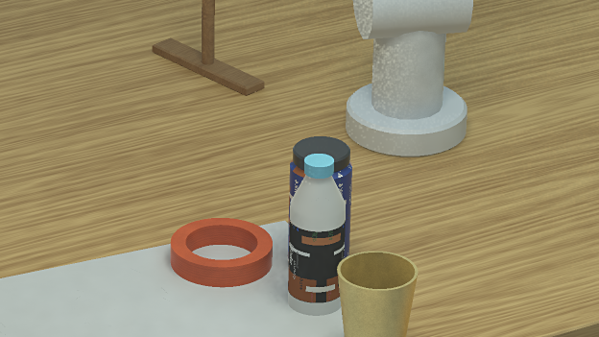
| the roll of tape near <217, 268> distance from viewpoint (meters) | 3.37 |
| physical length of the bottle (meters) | 0.17 |
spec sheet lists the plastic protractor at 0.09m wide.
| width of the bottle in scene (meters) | 0.06 |
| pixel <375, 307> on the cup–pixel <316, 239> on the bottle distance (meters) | 0.13 |
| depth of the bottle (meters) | 3.29 |
